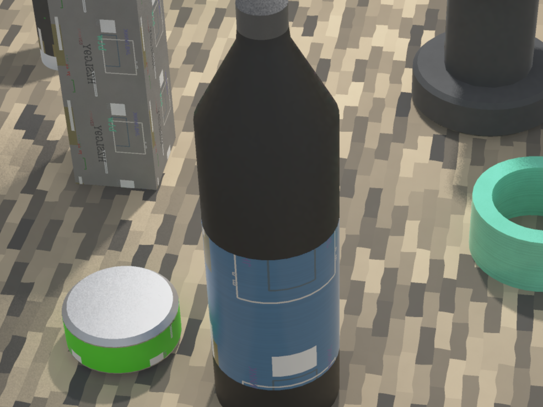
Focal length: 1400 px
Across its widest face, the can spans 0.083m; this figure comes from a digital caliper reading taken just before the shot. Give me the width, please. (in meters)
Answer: 0.083m
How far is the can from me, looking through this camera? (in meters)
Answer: 0.992m
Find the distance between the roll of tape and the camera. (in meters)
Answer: 1.023m
